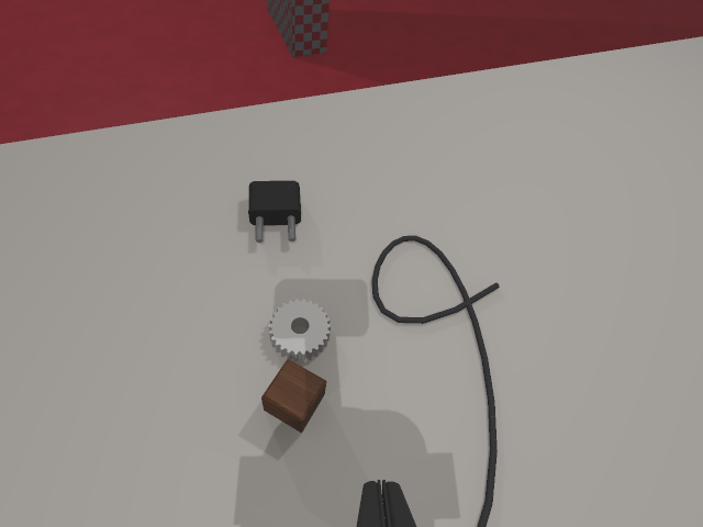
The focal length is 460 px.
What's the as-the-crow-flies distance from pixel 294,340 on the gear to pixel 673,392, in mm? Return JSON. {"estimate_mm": 206}
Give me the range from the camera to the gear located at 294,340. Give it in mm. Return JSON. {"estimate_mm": 231}
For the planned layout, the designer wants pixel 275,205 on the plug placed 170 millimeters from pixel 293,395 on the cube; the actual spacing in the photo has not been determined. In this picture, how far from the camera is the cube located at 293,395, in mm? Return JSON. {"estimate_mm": 204}
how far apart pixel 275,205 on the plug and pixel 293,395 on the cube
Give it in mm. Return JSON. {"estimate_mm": 118}
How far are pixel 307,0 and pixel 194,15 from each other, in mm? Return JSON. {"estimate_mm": 460}
